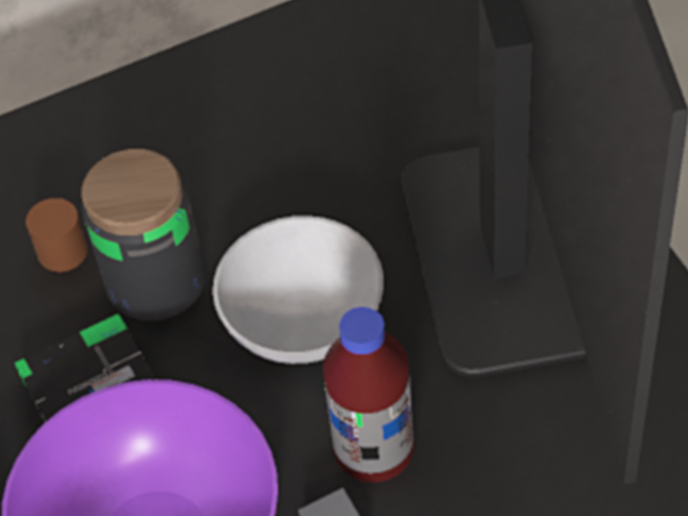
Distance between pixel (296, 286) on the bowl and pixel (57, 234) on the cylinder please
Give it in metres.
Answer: 0.19
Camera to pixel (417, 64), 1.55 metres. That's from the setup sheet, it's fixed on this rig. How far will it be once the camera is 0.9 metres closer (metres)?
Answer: 0.65
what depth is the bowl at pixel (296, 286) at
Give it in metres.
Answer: 1.41
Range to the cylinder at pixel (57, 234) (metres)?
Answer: 1.41
